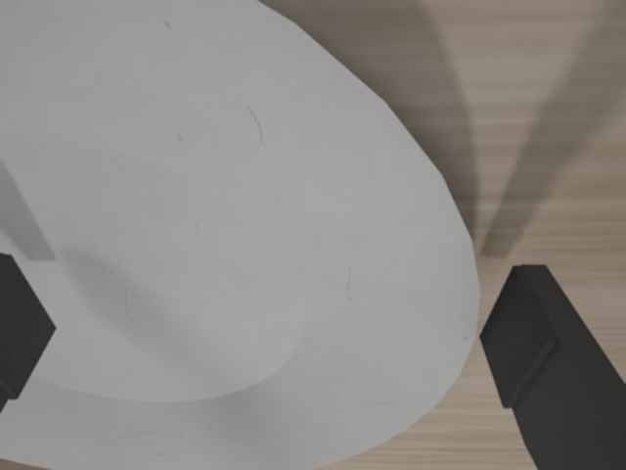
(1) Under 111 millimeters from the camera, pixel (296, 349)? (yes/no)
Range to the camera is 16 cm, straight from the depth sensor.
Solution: No.
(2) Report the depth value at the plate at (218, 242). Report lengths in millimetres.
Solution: Roughly 124 millimeters.
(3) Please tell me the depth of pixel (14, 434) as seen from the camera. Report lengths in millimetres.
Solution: Roughly 189 millimeters.
